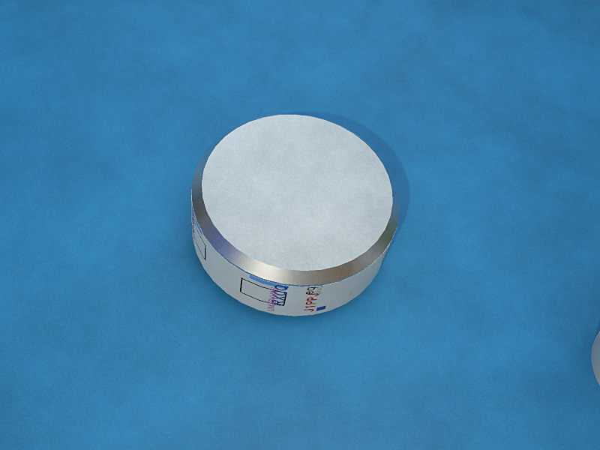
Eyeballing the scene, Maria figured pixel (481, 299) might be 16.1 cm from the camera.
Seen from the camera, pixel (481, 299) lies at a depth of 30.2 cm.
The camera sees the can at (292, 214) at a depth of 27.2 cm.
